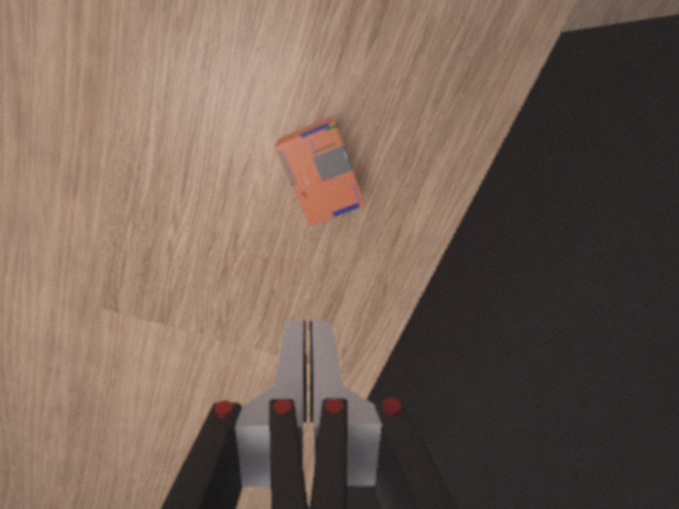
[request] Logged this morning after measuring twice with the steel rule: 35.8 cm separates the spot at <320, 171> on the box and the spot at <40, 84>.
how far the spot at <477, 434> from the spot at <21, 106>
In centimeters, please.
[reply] The 3D distance between the spot at <477, 434> and the spot at <21, 106> comes to 116.9 cm.
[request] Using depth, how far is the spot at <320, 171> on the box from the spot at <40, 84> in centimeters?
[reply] Measured in 3D, the distance from the spot at <320, 171> on the box to the spot at <40, 84> is 35.8 cm.
